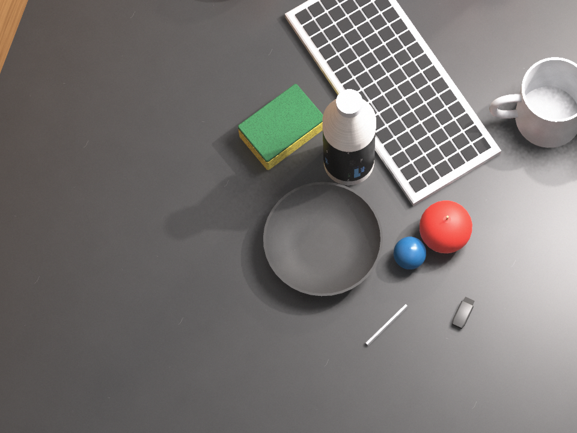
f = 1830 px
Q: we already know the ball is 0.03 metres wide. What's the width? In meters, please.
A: 0.03 metres
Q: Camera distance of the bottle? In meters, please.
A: 1.66 metres
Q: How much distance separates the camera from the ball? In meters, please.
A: 1.72 metres
